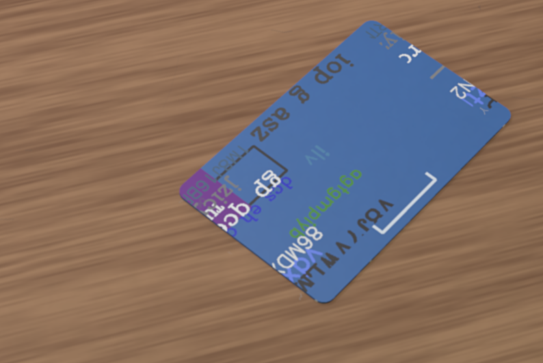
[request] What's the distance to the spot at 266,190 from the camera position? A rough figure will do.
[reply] about 41 cm
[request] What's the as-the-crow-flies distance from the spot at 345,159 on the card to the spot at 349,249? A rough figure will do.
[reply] about 3 cm
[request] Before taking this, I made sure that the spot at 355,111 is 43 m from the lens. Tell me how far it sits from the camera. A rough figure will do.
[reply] That 43 m doesn't fit this picture. I'd estimate 43 cm.
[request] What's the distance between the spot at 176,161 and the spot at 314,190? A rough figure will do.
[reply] about 4 cm
